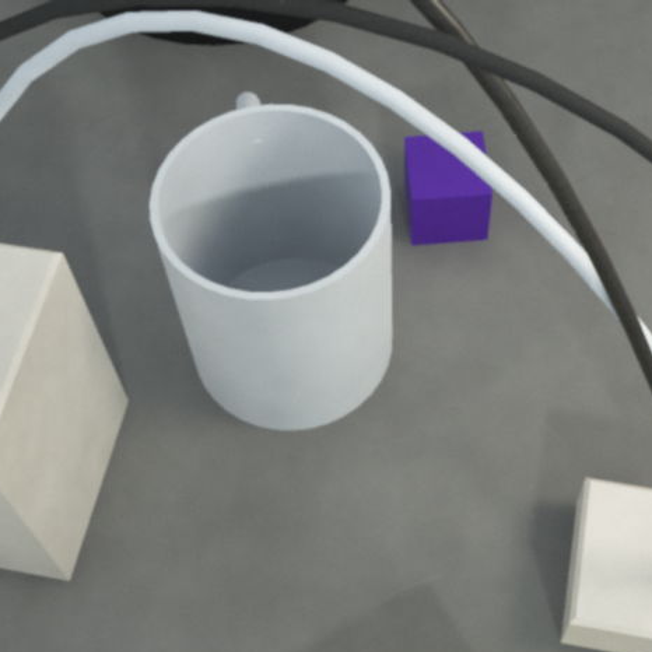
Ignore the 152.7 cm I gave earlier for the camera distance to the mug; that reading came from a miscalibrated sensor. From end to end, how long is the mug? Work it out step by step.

Distance from the camera ~ 49.0 cm
Edge pixels: (267, 105), (275, 428)
Span in pixels = sqrt((275 - 267)**2 + (428 - 105)**2) = 323 px
Focal length ~ 1180 px
Actual span = distance from the camera * span in pixels / focal length = 49.0 * 323 / 1180 = 13.4 cm
